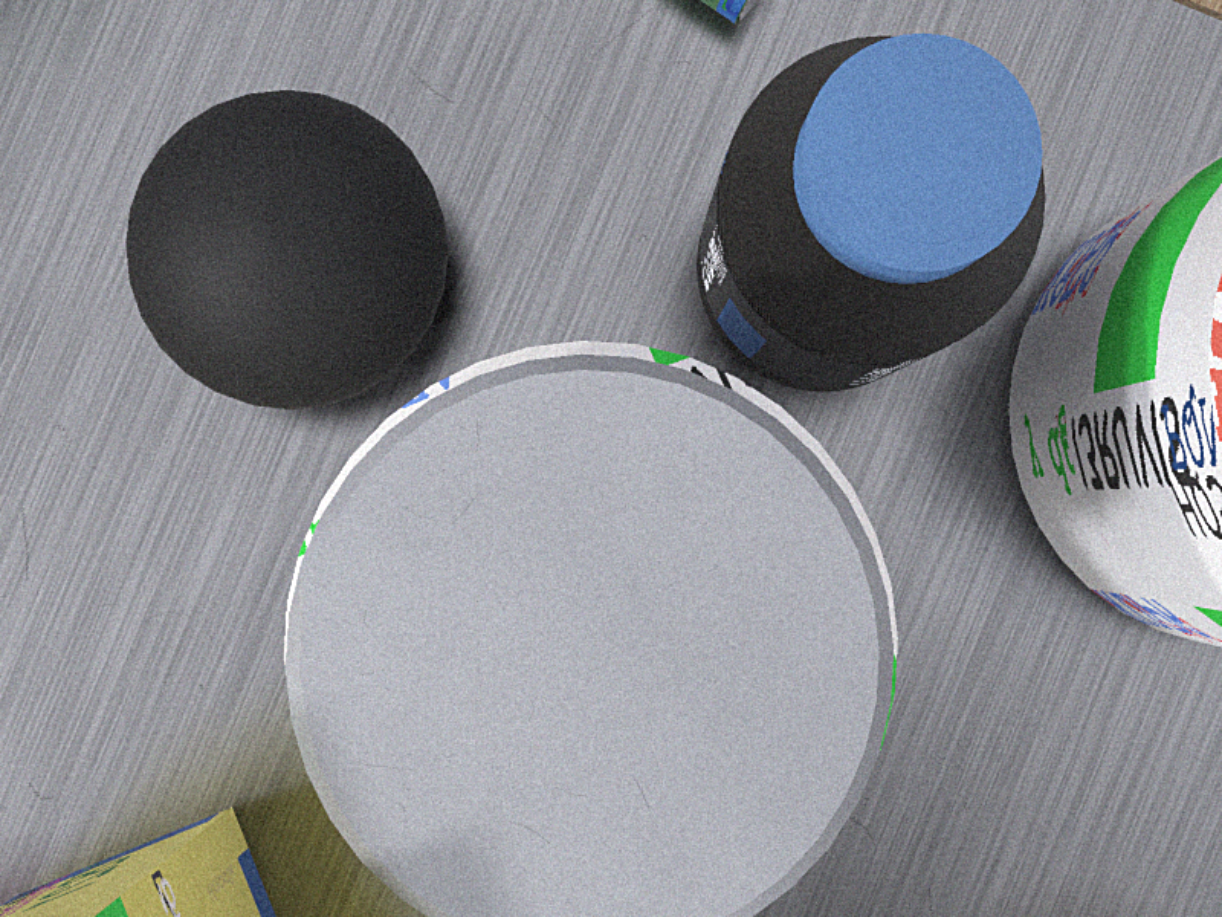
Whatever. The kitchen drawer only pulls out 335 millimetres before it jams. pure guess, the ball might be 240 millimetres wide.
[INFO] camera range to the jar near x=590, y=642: 229 millimetres
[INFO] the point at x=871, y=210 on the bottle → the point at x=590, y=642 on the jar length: 65 millimetres
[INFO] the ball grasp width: 52 millimetres
